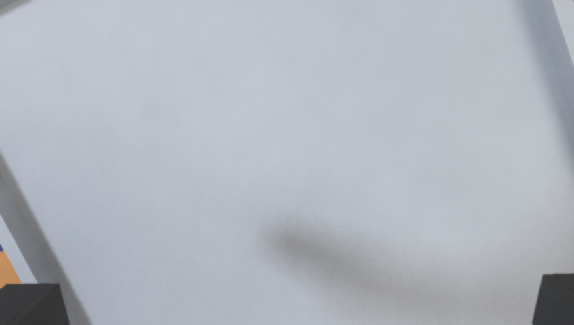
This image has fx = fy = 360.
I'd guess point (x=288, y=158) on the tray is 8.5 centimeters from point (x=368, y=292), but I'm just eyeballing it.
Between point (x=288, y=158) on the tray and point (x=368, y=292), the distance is 7 centimeters.
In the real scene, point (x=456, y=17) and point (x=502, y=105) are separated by 4 centimeters, point to point.
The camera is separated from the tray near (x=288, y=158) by 15.4 centimeters.
